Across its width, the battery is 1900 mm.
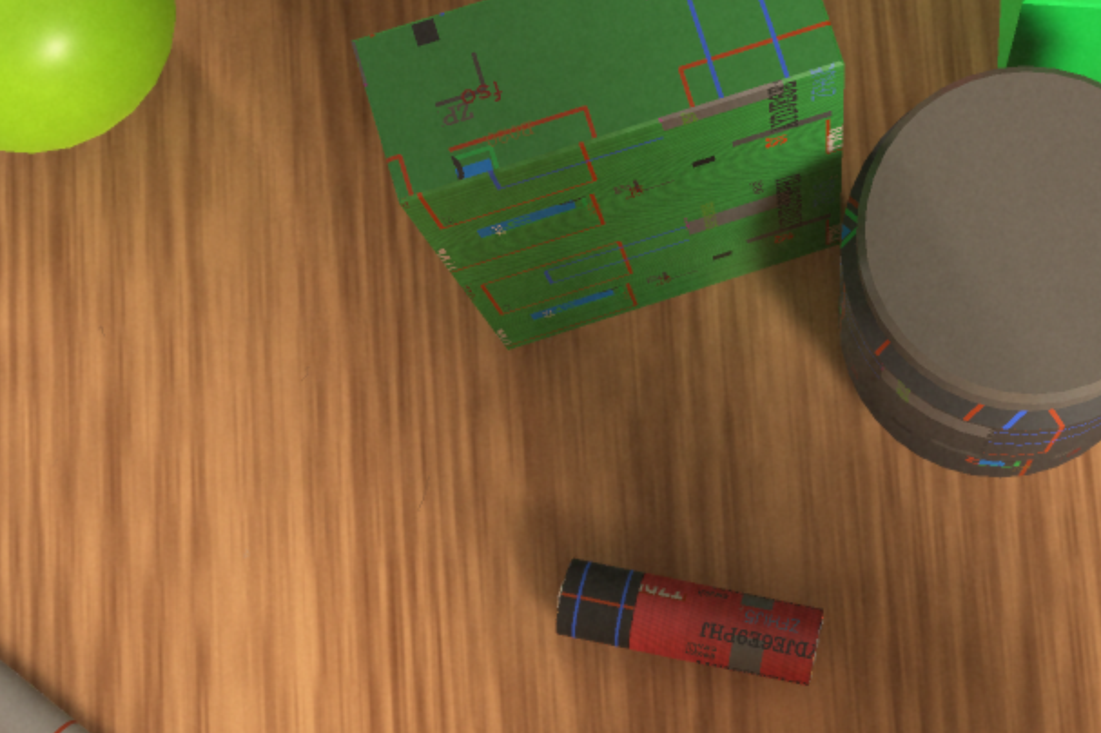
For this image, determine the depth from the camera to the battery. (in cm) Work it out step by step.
1900 mm can't be right, so I'll go by the picture.
True size: about 2.1 cm
Edges: (680, 659), (695, 583)
Apparent size = sqrt((695 - 680)^2 + (659 - 583)^2) = 77 px
Focal length: about 2370 px
Distance from the camera = focal length * true size / apparent size = 2370 * 2.1 / 77 = 64.6 cm
